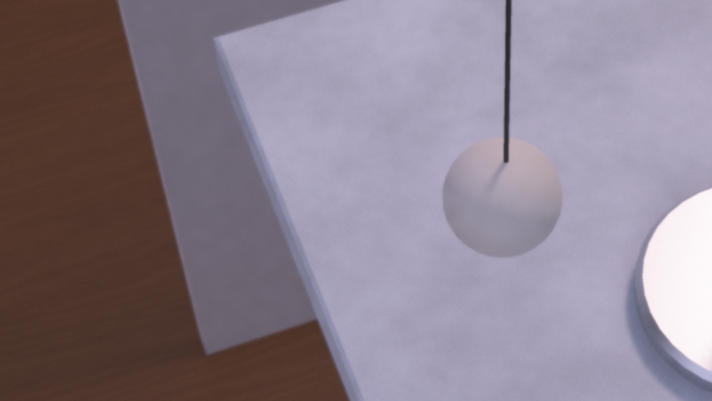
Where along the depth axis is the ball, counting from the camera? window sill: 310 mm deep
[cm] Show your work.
Real span ≈ 4.2 cm
Edges: (442, 197), (562, 197)
Span in the image = 562 - 442 = 120 px
Focal length ≈ 1820 px
Distance = focal length * real span / span in the image = 1820 * 4.2 / 120 = 63.7 cm
